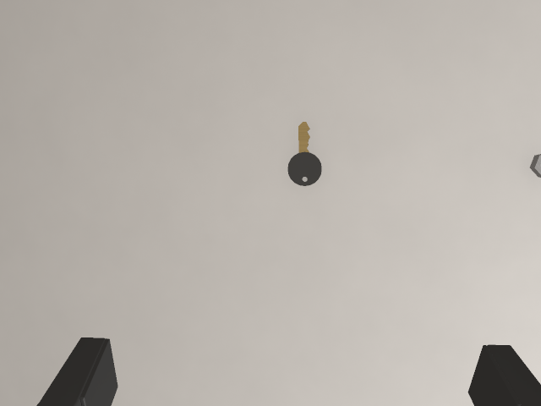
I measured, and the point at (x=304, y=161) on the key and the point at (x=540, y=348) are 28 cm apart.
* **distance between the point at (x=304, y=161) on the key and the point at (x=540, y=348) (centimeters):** 28
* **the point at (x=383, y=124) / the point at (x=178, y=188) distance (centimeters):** 20.6
